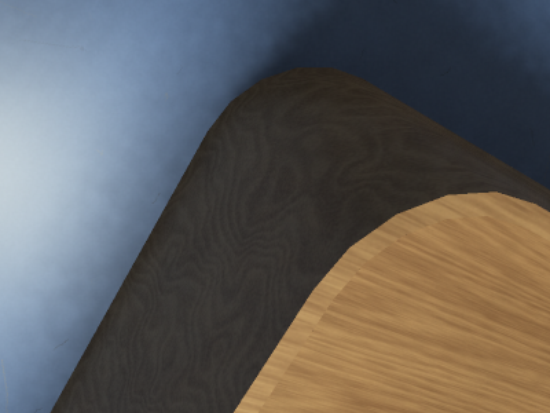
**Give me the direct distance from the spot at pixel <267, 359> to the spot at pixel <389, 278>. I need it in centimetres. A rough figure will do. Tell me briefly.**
~10 centimetres

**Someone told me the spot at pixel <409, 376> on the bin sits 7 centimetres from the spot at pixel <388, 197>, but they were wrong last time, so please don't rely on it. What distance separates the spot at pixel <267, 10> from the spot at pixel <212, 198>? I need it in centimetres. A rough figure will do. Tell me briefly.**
I'd say 5 centimetres.

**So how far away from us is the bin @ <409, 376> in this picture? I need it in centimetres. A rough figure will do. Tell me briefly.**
25 centimetres.

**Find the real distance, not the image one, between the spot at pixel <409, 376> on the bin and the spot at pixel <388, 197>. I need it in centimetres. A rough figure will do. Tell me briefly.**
About 14 centimetres, straight-line.

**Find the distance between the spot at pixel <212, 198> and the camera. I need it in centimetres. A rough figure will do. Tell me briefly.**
The spot at pixel <212, 198> sits about 17 centimetres away.

